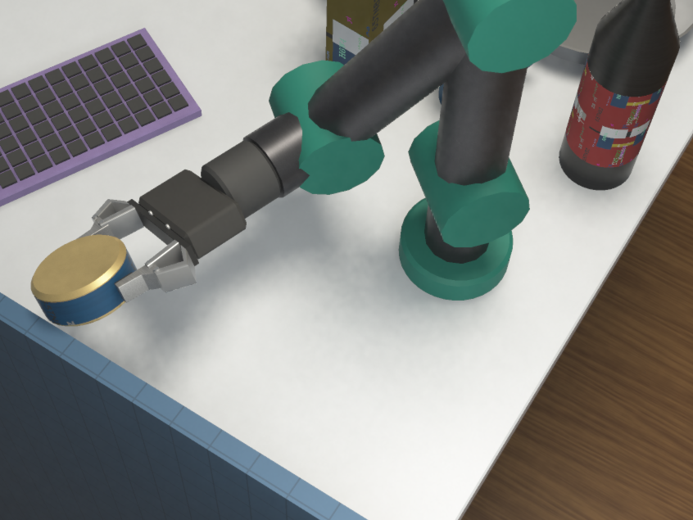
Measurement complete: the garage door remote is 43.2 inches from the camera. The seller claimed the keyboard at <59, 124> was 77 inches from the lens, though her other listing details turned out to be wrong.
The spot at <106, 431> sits 42.8 inches from the camera.
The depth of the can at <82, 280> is 38.9 inches.
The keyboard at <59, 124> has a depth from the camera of 48.9 inches.
